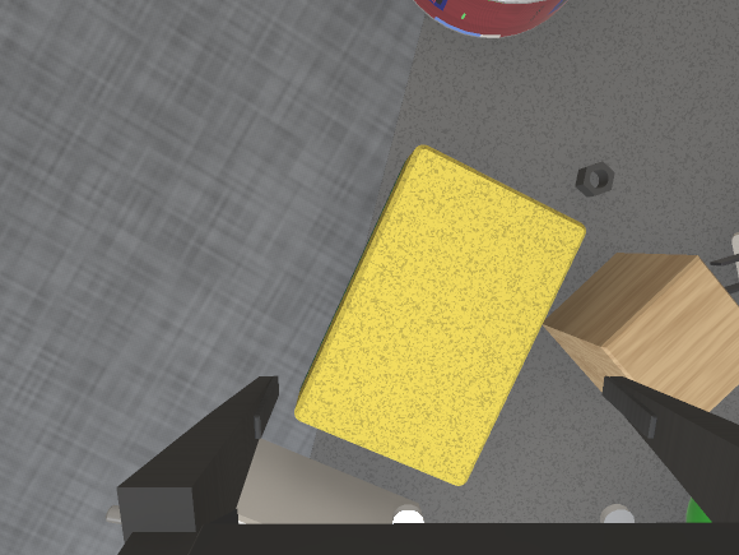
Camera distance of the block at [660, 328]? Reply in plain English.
The block at [660, 328] is at a depth of 15 cm.
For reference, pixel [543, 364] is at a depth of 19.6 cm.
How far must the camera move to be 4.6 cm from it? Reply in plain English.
That would be 15 cm.
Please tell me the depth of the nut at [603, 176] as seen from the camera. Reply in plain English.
Seen from the camera, the nut at [603, 176] lies at a depth of 18.8 cm.
